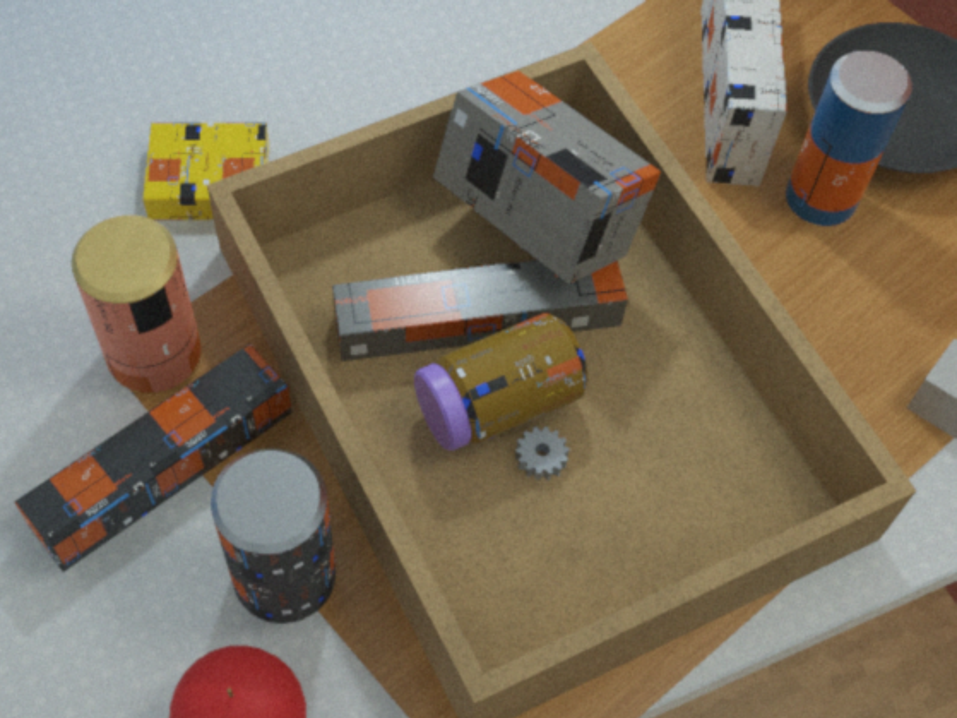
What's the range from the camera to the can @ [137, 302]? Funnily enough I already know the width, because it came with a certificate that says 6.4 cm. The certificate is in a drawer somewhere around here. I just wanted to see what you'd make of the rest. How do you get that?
Physical size ≈ 6.4 cm, as given
Edges: (90, 320), (186, 288)
Size in the image = √((186 − 90)² + (320 − 288)²) = 101 px
Focal length ≈ 1390 px
Depth = focal length × physical size ÷ size in the image = 1390 × 6.4 ÷ 101 = 88.1 cm
